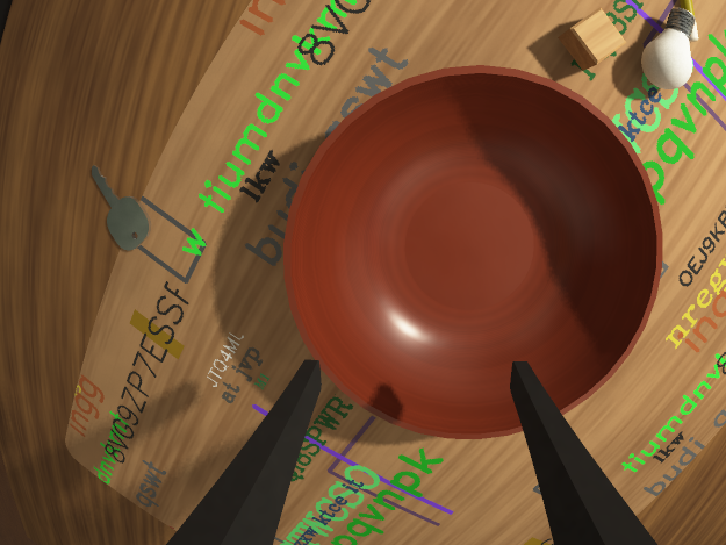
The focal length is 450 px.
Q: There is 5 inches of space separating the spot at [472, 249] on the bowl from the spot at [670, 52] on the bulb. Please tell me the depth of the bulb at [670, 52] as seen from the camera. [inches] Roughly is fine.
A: approximately 6 inches
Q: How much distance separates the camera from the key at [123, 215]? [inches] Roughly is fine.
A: approximately 8 inches
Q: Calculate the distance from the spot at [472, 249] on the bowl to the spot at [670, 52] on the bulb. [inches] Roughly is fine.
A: 5 inches
